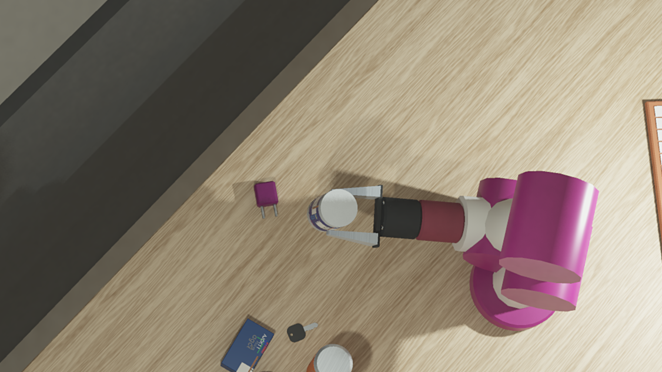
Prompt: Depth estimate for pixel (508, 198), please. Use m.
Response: 2 metres.

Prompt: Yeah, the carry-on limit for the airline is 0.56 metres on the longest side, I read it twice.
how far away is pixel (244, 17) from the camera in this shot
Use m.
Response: 2.4 metres.

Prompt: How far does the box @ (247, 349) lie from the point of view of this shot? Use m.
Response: 2.04 metres.

